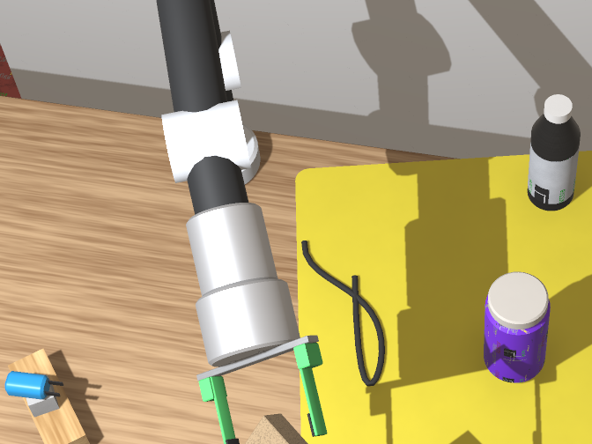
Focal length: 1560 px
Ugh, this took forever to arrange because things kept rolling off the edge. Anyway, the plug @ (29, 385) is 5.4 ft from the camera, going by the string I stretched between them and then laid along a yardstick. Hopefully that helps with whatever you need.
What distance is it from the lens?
5.4 ft

